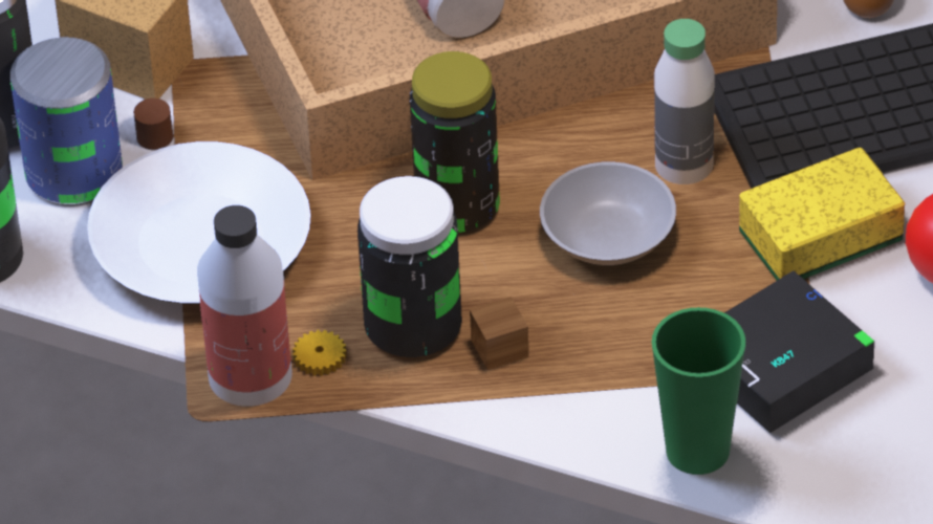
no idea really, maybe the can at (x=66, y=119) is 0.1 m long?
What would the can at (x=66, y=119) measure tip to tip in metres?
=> 0.13
